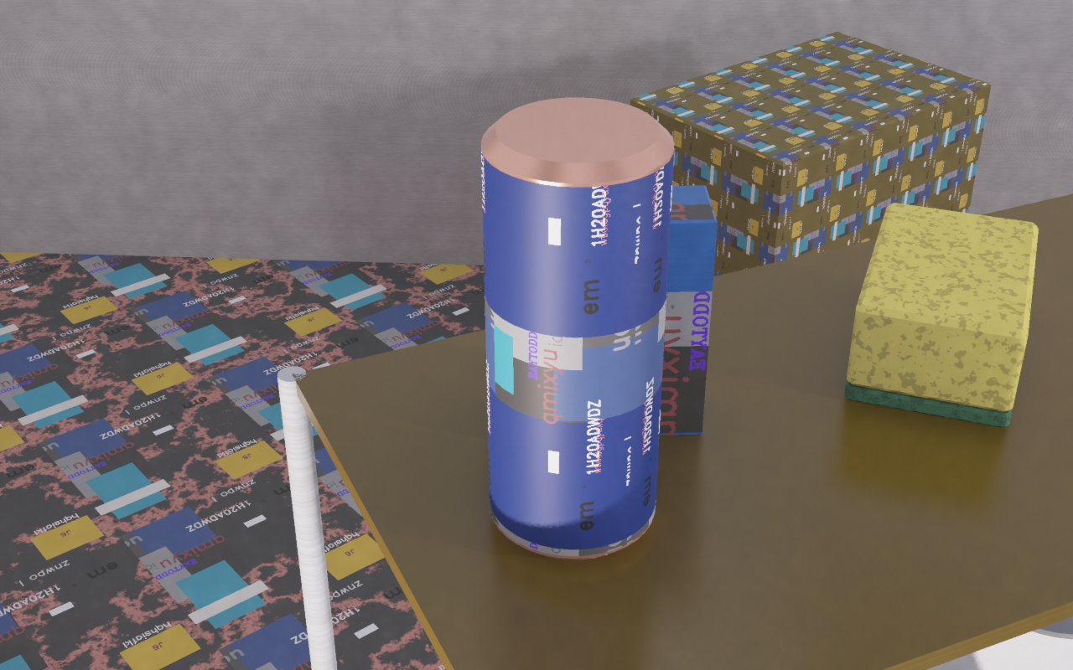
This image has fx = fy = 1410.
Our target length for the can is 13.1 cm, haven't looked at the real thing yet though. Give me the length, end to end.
13.9 cm
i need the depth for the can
38.7 cm
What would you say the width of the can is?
5.1 cm
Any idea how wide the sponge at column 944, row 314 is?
5.7 cm
